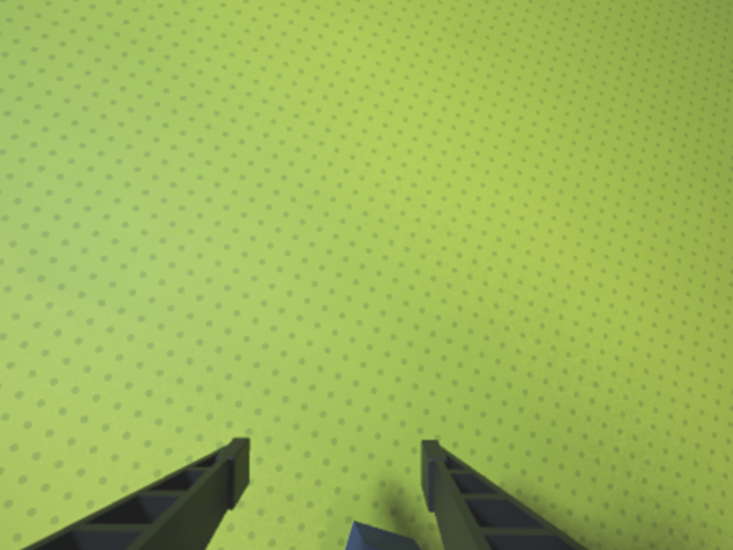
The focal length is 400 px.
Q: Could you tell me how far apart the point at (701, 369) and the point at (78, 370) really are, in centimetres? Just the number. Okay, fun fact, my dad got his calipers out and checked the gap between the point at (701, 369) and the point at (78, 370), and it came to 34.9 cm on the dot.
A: 34.9
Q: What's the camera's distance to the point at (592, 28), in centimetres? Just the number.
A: 30.8
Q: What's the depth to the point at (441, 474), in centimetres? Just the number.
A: 9.1
